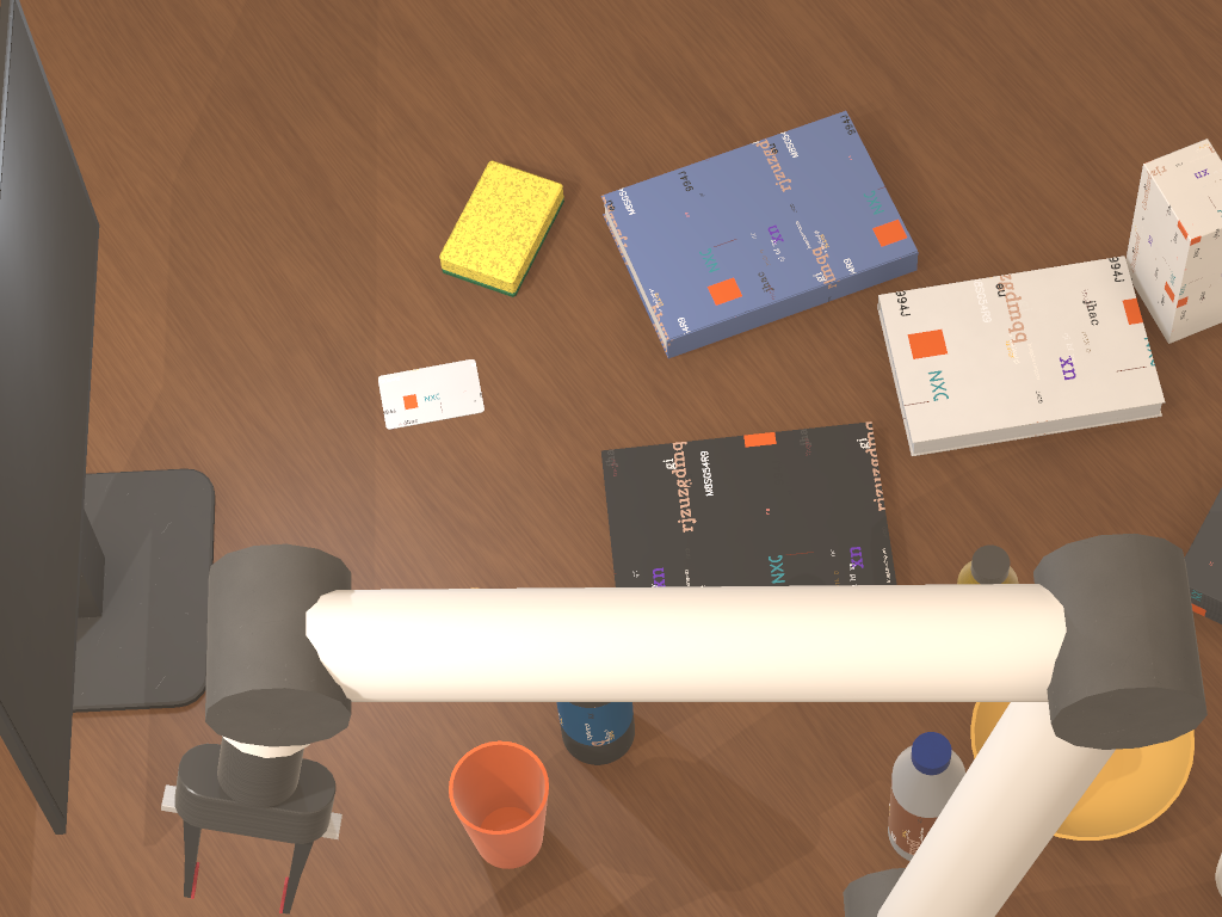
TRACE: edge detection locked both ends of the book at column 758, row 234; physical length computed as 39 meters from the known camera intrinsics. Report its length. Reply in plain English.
I think there's been a mix-up: it looks like 0.24 meters, not 39 meters.
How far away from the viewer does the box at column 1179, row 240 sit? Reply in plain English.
About 2.58 meters from the camera.
